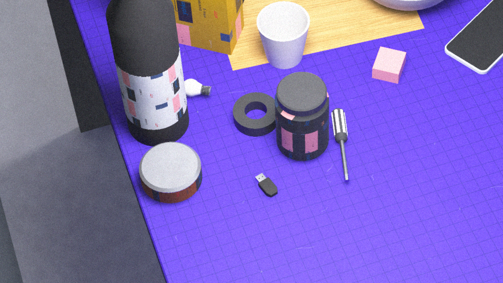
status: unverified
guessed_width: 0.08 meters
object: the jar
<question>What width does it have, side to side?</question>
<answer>0.07 meters</answer>
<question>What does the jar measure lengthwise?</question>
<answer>0.13 meters</answer>
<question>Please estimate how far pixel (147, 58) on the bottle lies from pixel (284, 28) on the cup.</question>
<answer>0.3 meters</answer>
